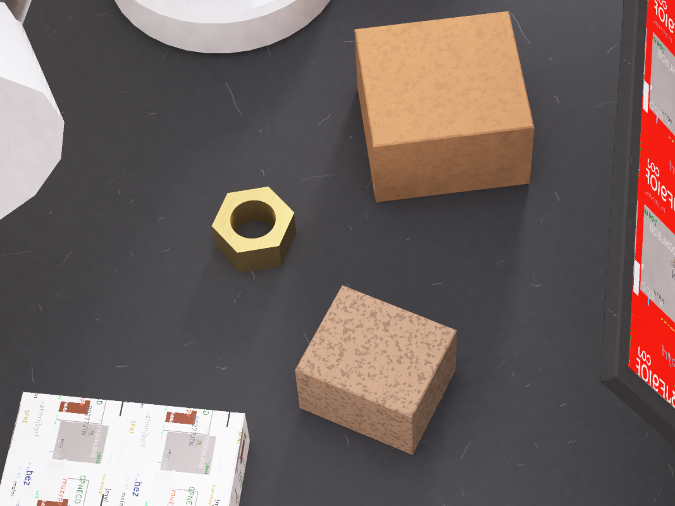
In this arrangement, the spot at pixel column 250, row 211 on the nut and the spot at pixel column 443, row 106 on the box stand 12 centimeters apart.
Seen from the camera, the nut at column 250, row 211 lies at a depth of 101.7 centimeters.
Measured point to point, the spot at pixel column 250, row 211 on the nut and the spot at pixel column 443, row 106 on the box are 12 centimeters apart.
